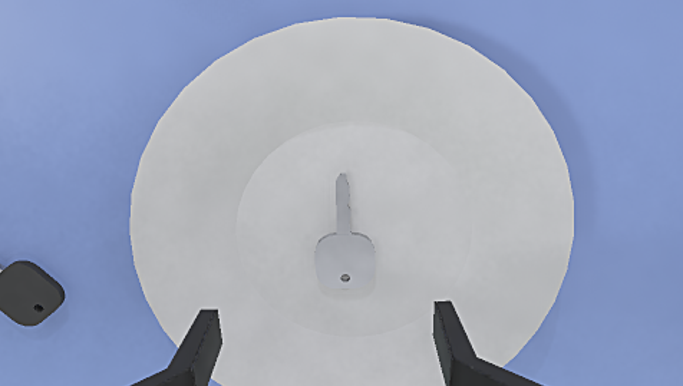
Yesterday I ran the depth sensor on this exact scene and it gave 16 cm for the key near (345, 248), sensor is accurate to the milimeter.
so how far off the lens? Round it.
16 cm
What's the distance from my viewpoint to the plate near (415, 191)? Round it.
16 cm
